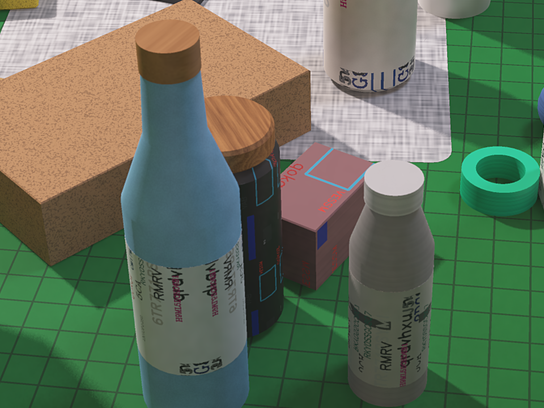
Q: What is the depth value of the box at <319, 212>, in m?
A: Around 0.851 metres.
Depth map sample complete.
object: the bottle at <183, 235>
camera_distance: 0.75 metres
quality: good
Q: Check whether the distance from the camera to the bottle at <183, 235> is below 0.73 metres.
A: Nope.
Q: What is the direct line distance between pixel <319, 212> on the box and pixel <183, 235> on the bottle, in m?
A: Around 0.183 metres.
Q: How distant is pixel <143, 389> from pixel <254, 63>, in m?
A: Around 0.299 metres.
